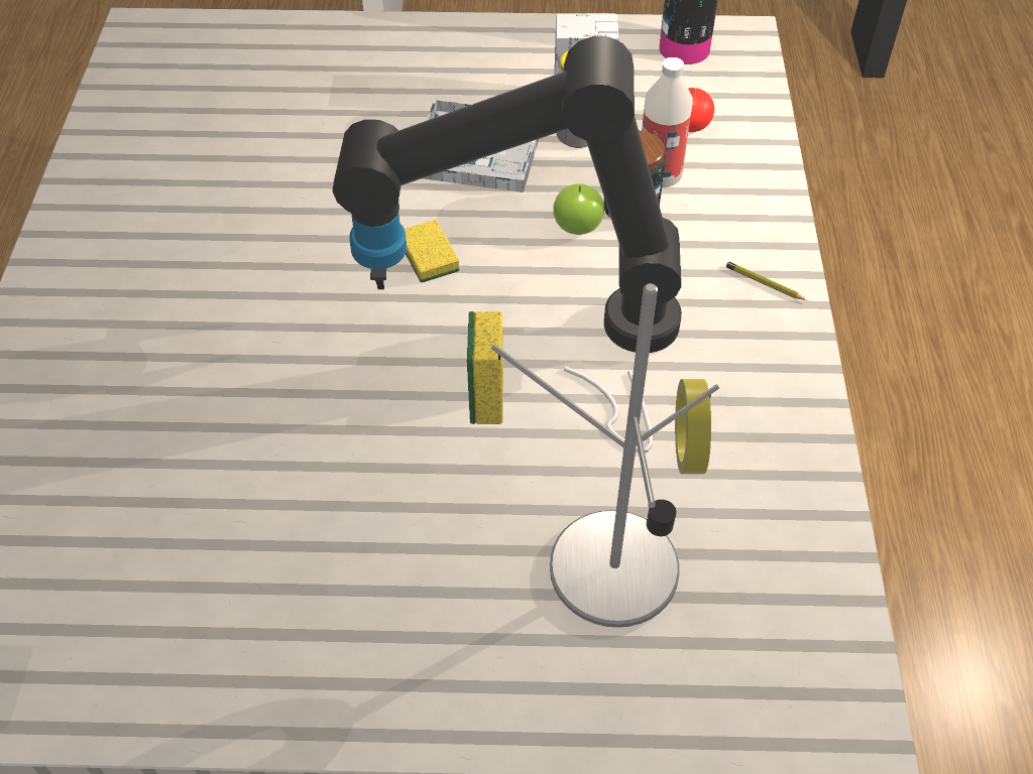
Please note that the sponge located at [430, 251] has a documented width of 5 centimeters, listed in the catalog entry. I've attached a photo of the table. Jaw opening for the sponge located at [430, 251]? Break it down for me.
Actual size = 5.0 cm, as given
There's nothing to calculate: the width is 5.0 cm.
